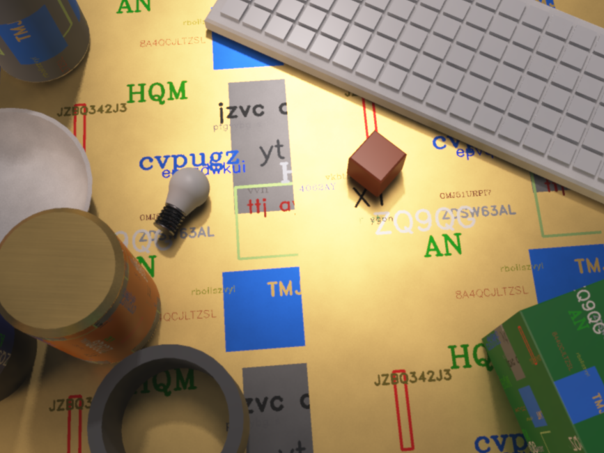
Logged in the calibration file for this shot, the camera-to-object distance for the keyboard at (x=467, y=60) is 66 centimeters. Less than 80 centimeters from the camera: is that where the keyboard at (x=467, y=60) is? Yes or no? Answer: Yes
